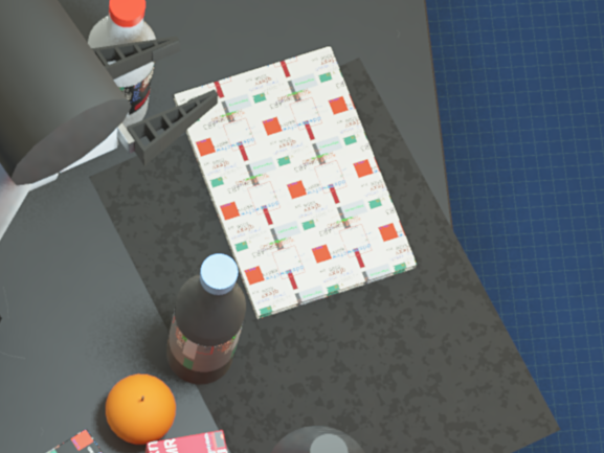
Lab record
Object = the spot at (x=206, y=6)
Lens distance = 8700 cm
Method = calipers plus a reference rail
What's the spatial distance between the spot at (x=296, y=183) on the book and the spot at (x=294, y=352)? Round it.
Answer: About 16 cm
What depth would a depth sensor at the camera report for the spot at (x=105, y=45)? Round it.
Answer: About 294 cm
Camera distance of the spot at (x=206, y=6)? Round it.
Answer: I think there's been a mix-up: it looks like 314 cm, not 8700 cm.
